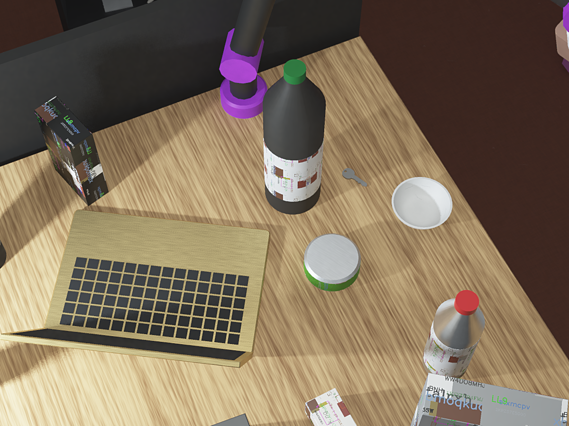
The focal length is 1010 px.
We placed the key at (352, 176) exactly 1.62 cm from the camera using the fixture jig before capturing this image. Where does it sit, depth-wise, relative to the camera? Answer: I think there's been a mix-up: it looks like 1.62m, not 1.62 cm.
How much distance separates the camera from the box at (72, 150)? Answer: 1.46m or so.
